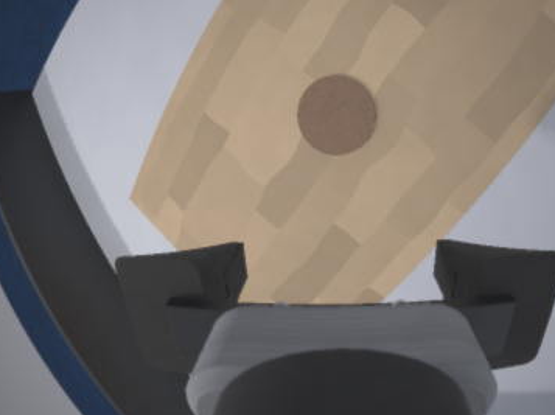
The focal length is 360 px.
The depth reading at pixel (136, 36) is 47.4cm.
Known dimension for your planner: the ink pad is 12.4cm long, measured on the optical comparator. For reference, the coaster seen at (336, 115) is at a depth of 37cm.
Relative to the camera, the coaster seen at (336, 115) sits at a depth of 37cm.
